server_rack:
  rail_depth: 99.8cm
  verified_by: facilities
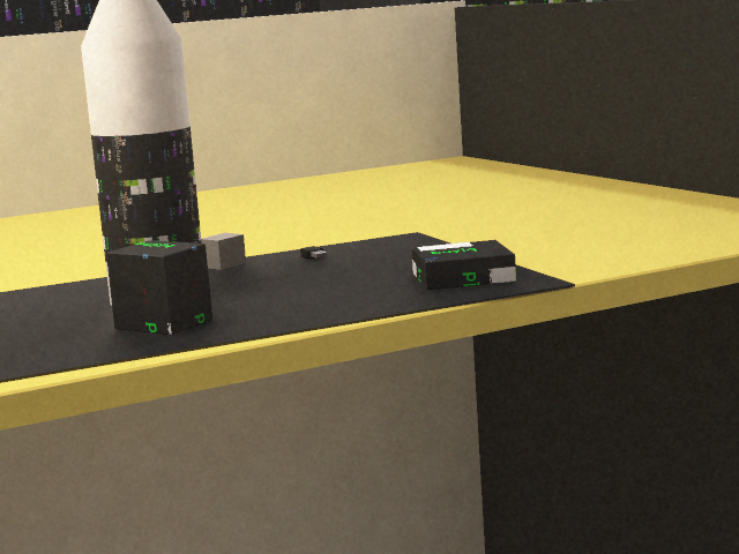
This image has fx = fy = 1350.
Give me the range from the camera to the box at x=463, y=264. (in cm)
119.7 centimetres
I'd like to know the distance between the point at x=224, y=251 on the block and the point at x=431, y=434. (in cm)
90.1 centimetres
